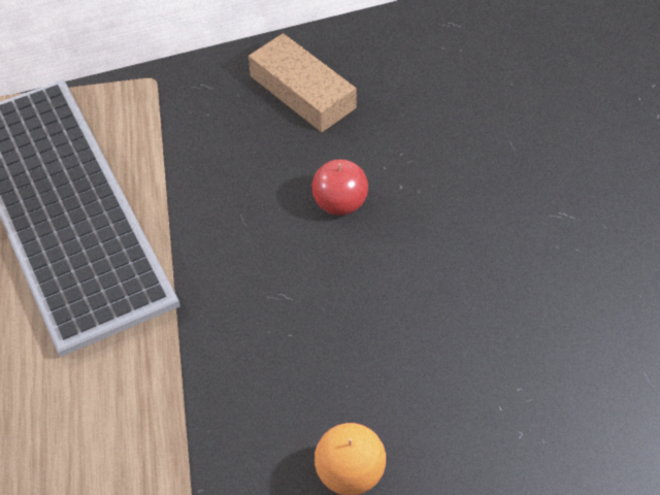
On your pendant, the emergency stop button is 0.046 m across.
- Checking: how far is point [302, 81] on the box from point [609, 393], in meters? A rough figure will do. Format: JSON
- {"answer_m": 0.5}
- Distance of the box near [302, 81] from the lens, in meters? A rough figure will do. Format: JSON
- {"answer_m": 1.26}
